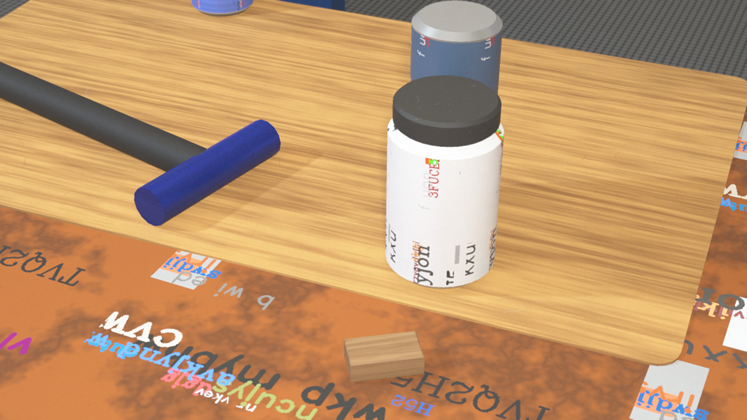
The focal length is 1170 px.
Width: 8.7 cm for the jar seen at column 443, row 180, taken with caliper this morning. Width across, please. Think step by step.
True size ≈ 8.7 cm, as given
No estimate is needed, so the answer is 8.7 cm.
